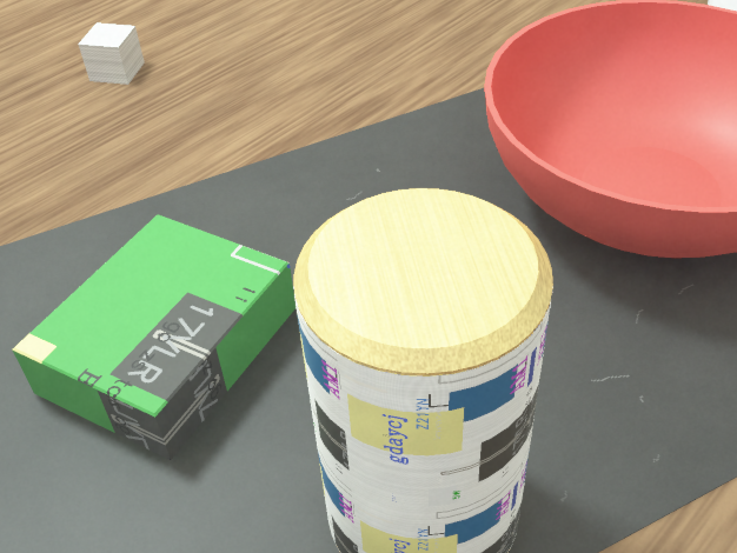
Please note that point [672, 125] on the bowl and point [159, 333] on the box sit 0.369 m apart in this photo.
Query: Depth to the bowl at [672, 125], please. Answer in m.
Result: 0.592 m
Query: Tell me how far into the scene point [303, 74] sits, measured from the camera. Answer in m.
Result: 0.679 m
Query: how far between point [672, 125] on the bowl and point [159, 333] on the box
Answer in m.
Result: 0.369 m
